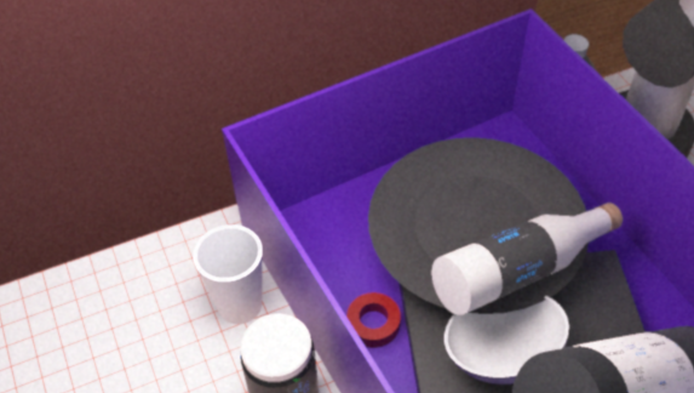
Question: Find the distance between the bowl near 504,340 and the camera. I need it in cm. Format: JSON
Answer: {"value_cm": 88.3}

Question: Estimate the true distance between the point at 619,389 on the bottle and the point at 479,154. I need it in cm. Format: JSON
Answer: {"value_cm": 40.6}

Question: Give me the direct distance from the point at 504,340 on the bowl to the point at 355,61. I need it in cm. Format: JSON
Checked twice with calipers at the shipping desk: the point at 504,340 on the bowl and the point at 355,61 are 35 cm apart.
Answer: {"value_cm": 35}

